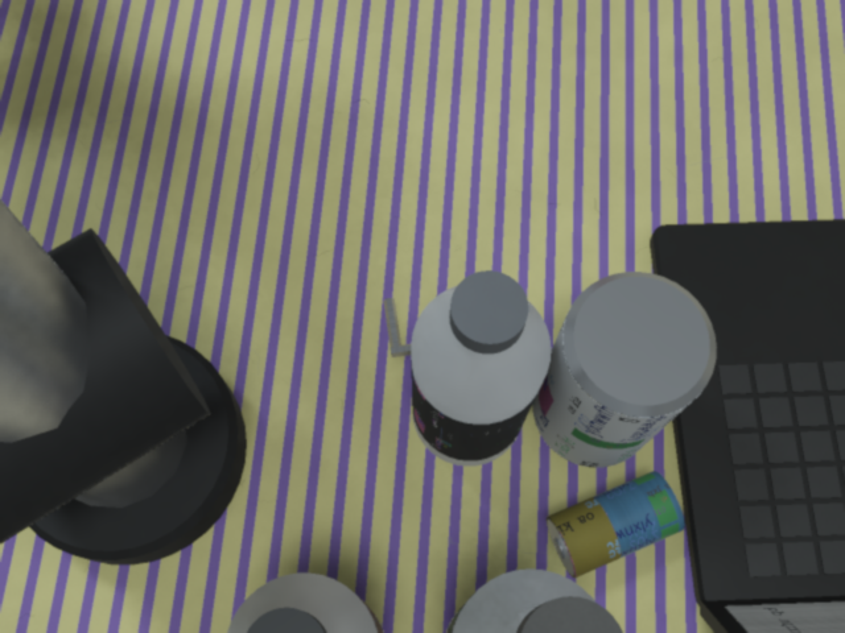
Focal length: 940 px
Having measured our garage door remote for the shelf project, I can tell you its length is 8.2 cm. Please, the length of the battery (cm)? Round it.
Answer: 6
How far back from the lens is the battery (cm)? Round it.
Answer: 46
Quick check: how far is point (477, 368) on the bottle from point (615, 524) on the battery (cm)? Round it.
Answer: 14
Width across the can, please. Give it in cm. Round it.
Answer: 6
